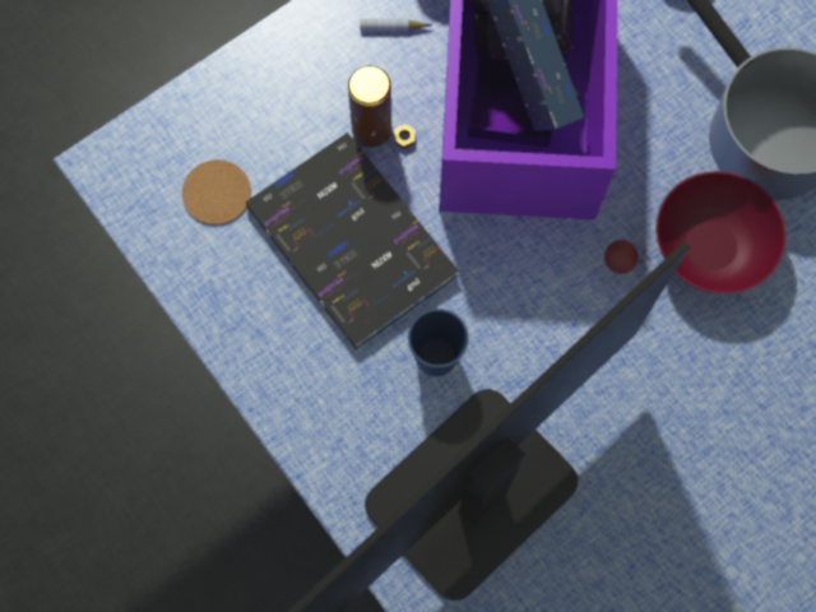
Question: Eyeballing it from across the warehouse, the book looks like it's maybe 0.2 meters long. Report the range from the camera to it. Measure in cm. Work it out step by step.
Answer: True span: about 23.7 cm
Endpoints: (297, 166), (408, 311)
Span in the image = sqrt((408 - 297)^2 + (311 - 166)^2) = 183 px
Focal length: about 1340 px
Distance from the camera = focal length * true span / span in the image = 1340 * 23.7 / 183 = 173.5 cm
